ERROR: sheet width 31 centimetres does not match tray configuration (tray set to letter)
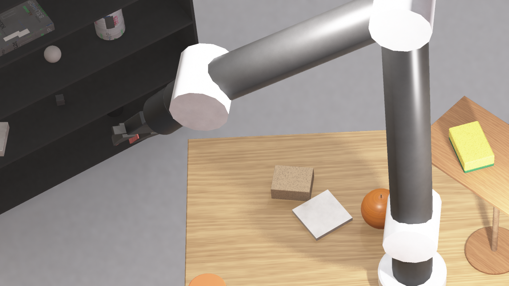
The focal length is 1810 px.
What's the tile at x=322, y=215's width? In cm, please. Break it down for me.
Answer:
Depth: about 357.7 cm
Edges: (303, 225), (340, 204)
Span in pixels = sqrt((340 - 303)^2 + (225 - 204)^2) = 43 px
Actual span = depth * span in pixels / focal length = 357.7 * 43 / 1810 = 8.5 cm
